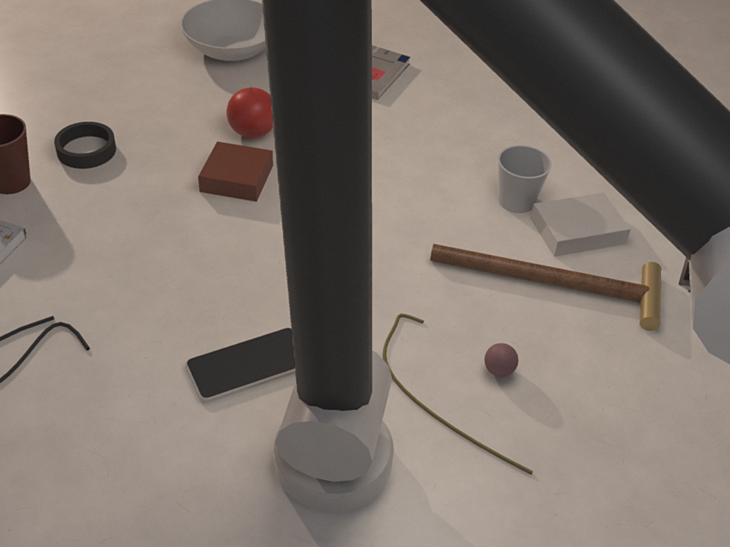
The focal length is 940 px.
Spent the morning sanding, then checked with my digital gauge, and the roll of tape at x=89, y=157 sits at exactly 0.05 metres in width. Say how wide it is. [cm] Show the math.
Physical span ≈ 5.0 cm, as given
Answer: 5.0 cm
